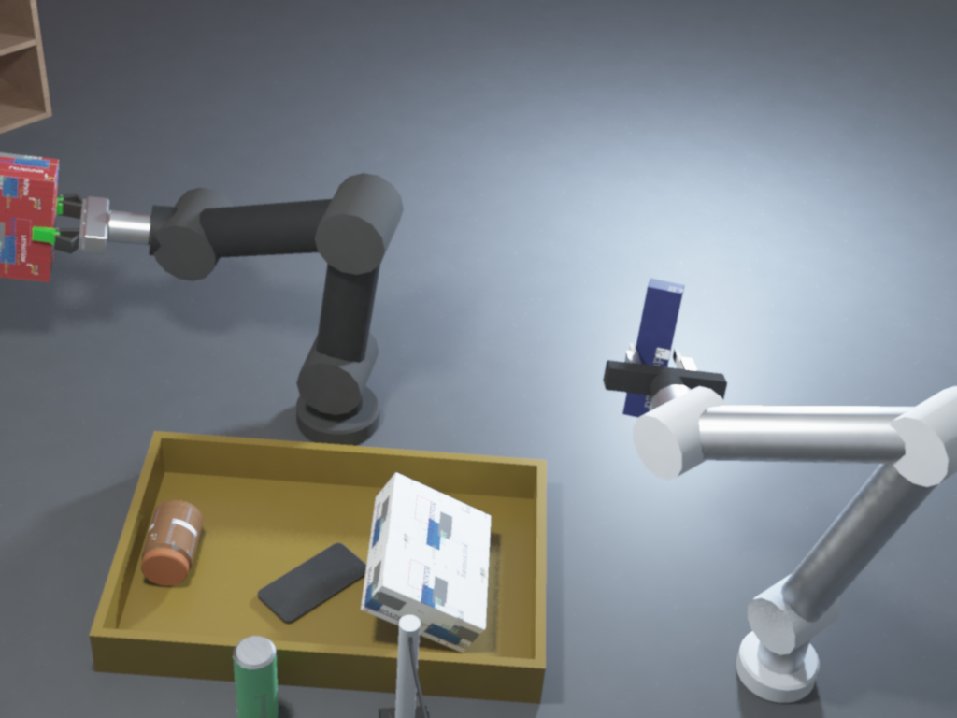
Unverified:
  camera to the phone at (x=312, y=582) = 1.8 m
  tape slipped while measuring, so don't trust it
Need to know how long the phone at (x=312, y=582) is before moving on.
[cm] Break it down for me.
Distance: about 207.8 cm
Edges: (270, 609), (355, 555)
Span in the image = sqrt((355 - 270)^2 + (609 - 555)^2) = 101 px
Focal length: about 1450 px
True span = distance * span in the image / focal length = 207.8 * 101 / 1450 = 14.5 cm
